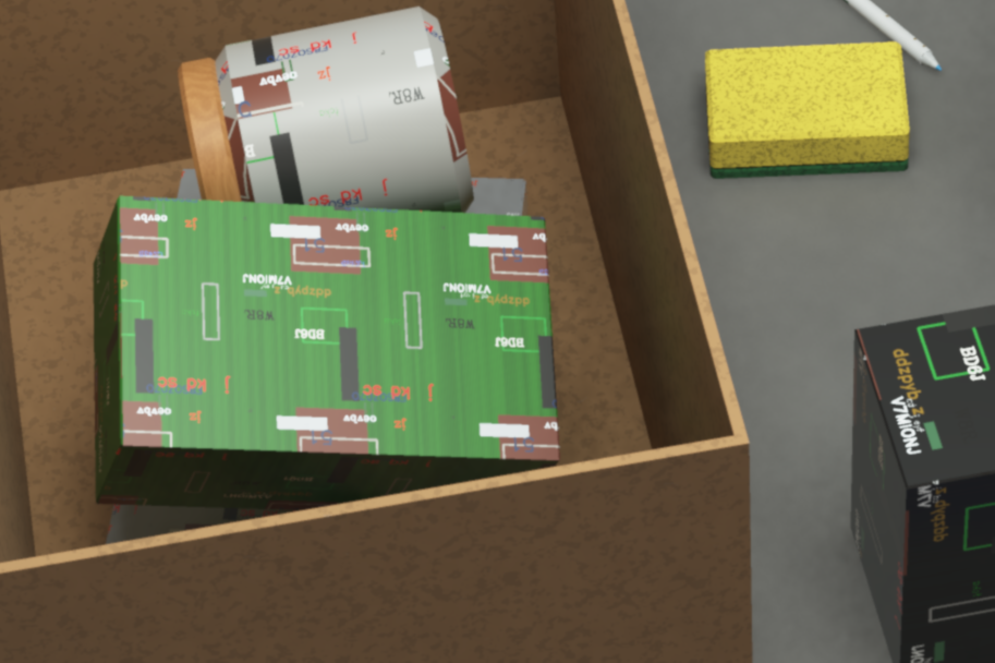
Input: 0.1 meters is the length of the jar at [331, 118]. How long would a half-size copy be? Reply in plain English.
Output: That would be 0.05 meters.
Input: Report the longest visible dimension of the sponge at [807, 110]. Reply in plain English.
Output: 0.08 meters end to end.
